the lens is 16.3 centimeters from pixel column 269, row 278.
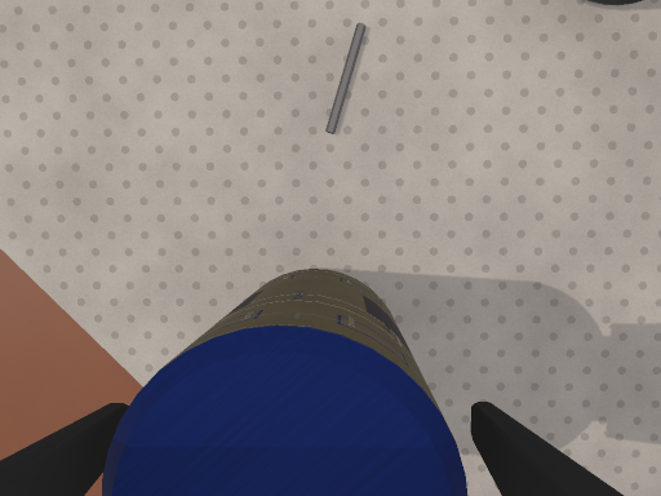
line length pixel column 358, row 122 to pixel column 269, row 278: 6.4 centimeters
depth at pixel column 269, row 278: 16.3 centimeters
